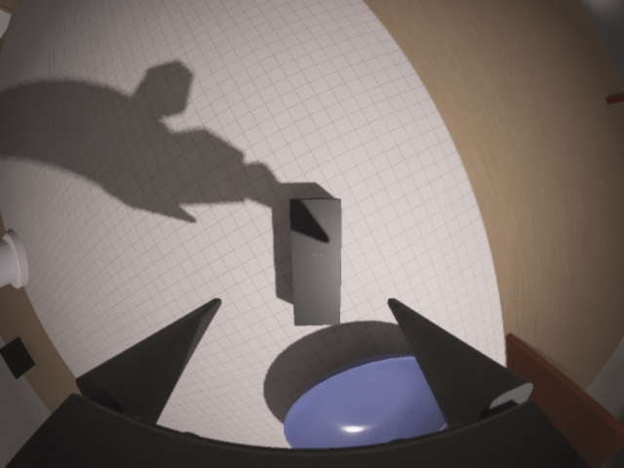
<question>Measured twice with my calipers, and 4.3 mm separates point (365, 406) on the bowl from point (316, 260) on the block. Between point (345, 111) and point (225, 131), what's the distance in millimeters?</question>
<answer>About 98 mm, straight-line.</answer>
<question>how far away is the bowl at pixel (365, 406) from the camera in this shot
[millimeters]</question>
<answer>The camera is 225 mm from the bowl at pixel (365, 406).</answer>
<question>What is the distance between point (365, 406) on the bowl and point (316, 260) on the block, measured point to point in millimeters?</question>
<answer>It looks closer to 193 mm, so I'd double-check that 4.3 mm.</answer>
